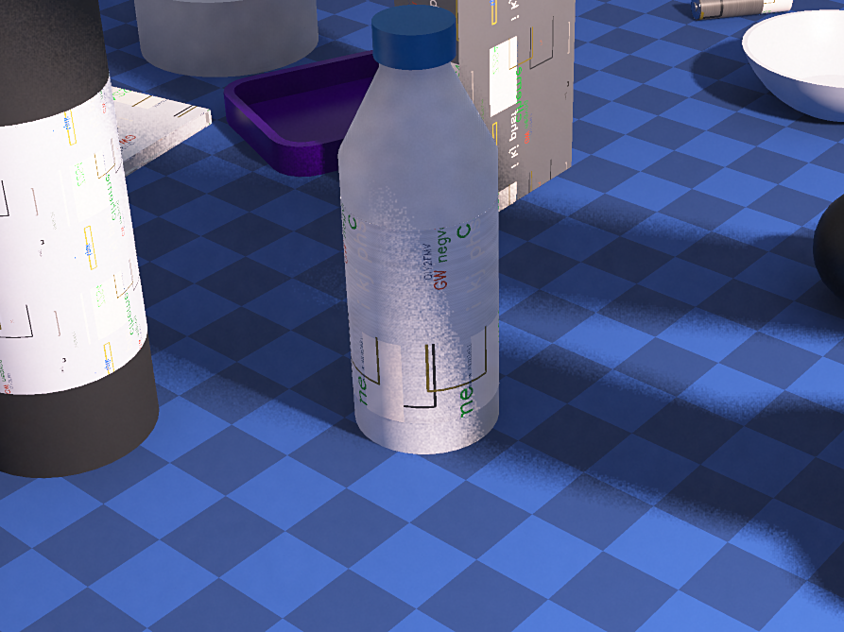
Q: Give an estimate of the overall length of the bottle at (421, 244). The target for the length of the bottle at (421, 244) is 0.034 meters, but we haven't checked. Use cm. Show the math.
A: Distance: about 56.8 cm
Opposite edges: (416, 5), (421, 453)
Size in the image = sqrt((421 - 416)^2 + (453 - 5)^2) = 448 px
Focal length: about 1500 px
Real size = distance * size in the image / focal length = 56.8 * 448 / 1500 = 17.0 cm
